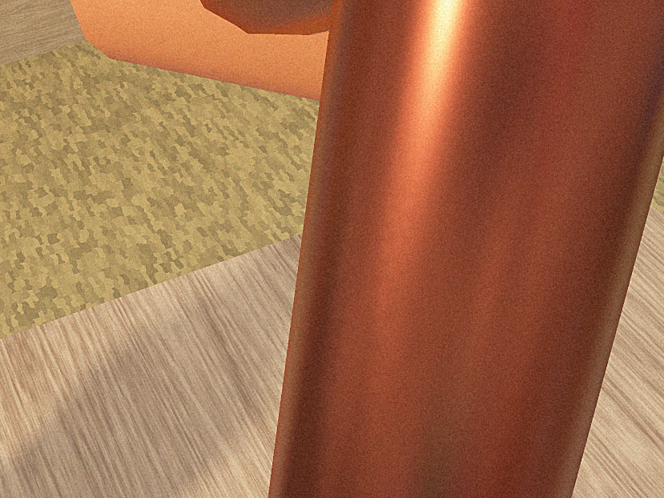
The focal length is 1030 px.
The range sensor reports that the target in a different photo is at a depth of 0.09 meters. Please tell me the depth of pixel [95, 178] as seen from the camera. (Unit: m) 2.273
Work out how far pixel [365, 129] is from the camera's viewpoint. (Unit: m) 0.18
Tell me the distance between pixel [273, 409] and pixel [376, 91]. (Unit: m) 0.438
